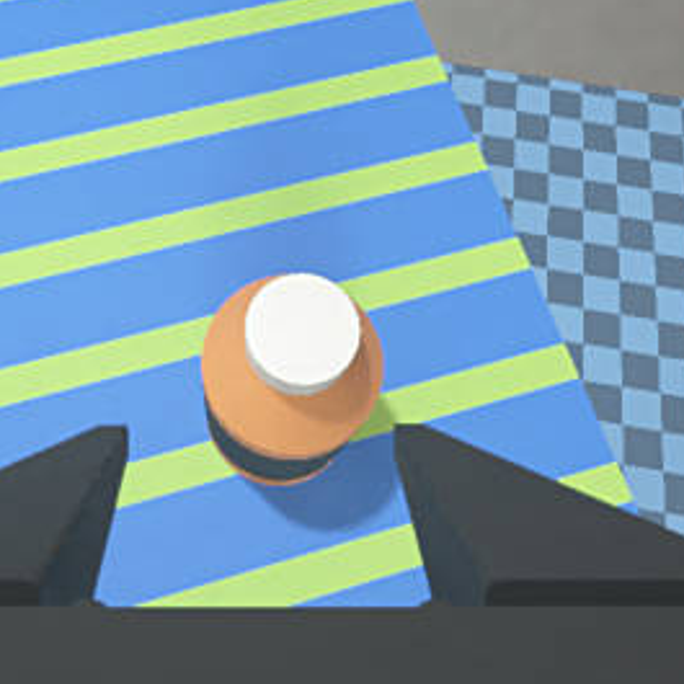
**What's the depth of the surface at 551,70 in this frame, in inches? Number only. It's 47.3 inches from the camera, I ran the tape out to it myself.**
47.3

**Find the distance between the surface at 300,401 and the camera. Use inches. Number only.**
9.8

